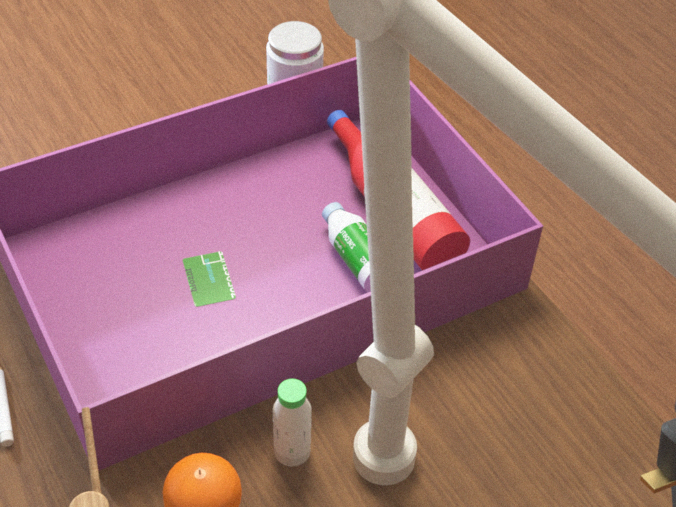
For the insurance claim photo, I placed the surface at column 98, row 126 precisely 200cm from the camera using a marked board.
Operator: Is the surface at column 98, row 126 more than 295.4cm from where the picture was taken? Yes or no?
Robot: no
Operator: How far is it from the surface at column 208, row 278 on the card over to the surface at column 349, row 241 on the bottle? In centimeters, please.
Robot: ~13.9cm
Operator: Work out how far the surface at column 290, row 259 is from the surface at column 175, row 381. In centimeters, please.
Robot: ~23cm
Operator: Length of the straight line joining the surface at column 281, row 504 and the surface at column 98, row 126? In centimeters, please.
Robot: ~128.4cm
